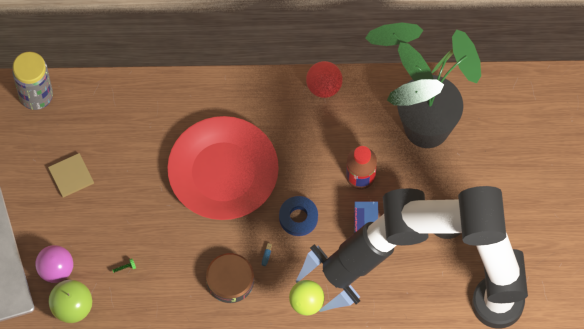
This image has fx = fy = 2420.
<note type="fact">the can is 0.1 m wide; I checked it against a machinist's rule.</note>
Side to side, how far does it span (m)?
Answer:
0.1 m
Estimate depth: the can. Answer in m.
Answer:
roughly 5.08 m
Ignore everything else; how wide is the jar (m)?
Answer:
roughly 0.07 m
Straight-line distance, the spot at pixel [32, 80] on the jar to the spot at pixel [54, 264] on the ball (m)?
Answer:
roughly 0.39 m
